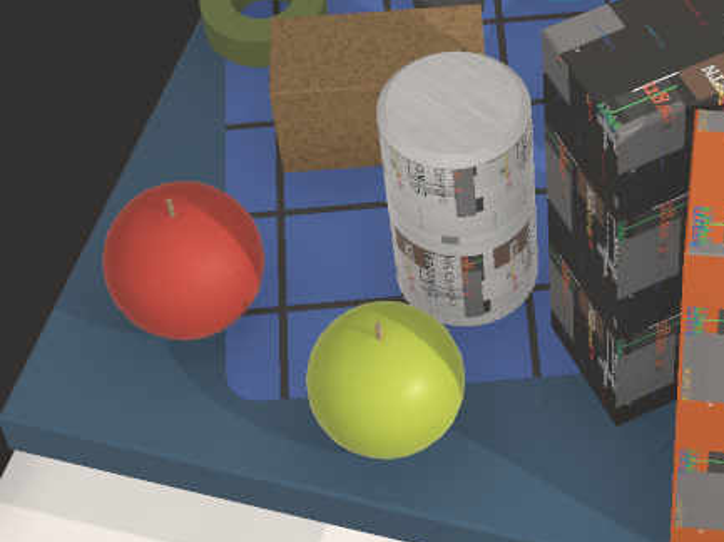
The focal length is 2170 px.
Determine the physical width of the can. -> Approx. 64 mm.
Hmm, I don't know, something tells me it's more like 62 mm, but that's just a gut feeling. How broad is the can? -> Approx. 64 mm.
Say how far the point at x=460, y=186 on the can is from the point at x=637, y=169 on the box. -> Approx. 112 mm.
